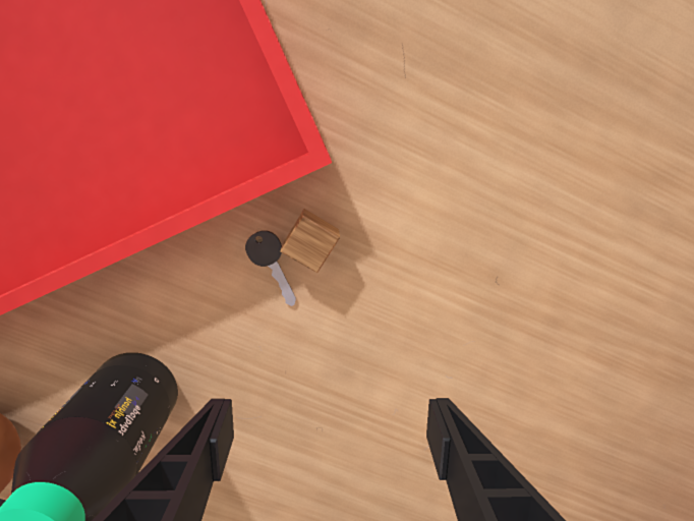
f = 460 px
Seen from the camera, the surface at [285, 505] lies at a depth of 296 millimeters.
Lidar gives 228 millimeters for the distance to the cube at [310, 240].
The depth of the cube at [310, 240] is 228 millimeters.
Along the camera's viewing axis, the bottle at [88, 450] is 191 millimeters out.
